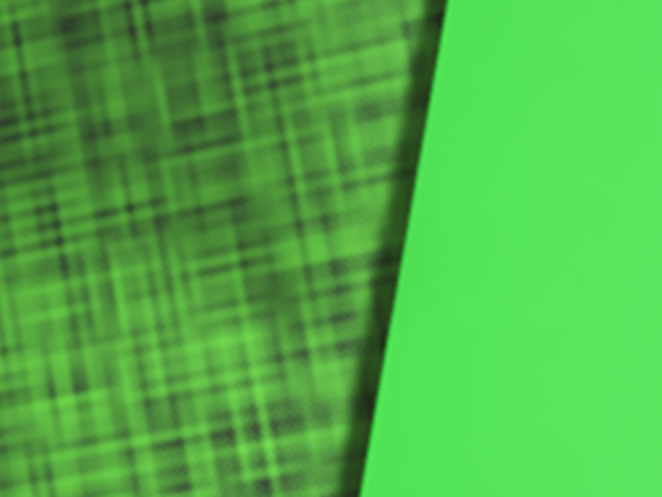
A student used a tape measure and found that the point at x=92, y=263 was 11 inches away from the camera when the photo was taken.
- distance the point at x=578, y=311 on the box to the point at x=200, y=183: 4.7 inches
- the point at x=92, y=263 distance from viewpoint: 11 inches
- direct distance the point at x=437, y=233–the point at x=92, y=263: 4.3 inches
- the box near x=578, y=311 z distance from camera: 8.6 inches
